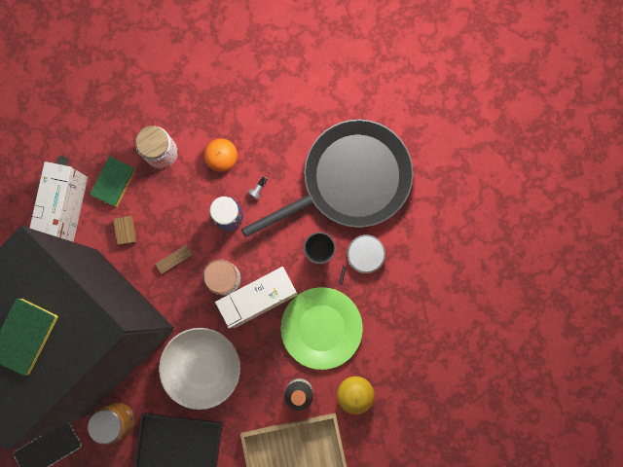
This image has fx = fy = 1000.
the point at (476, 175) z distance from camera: 2.24 metres
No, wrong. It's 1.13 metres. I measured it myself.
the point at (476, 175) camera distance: 1.13 metres
